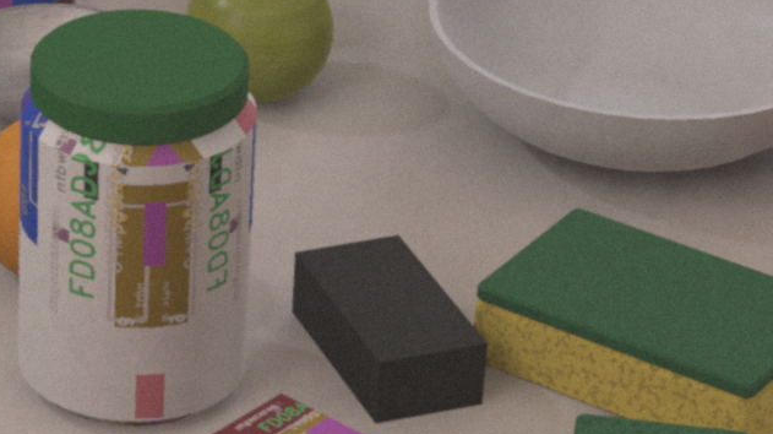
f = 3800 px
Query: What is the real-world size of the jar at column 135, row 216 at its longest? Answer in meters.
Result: 0.14 m
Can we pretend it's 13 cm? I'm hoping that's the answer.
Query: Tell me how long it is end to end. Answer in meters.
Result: 0.14 m
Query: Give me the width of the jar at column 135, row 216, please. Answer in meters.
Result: 0.08 m
